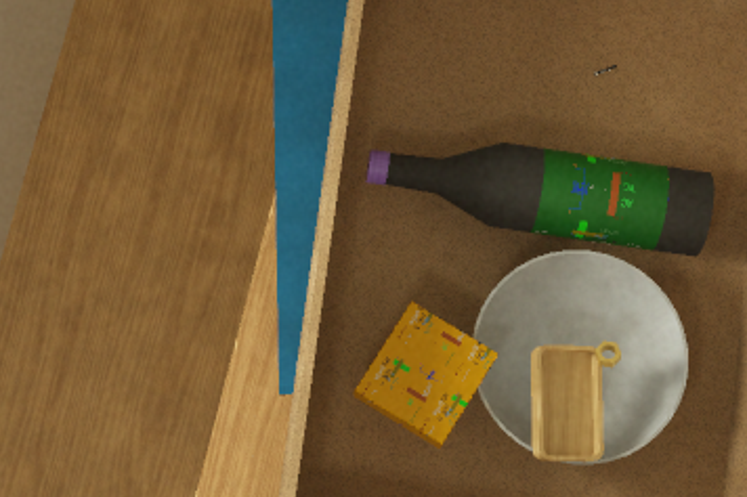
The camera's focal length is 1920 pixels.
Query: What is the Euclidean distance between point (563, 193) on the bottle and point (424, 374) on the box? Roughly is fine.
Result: 0.2m.
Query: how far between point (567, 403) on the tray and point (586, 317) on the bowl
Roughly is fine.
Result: 0.1m.
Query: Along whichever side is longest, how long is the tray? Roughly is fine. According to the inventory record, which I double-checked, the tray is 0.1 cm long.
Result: About 0.1m, going by the photo. Is 0.1 cm a typo?
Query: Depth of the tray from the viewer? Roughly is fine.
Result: 1.7m.
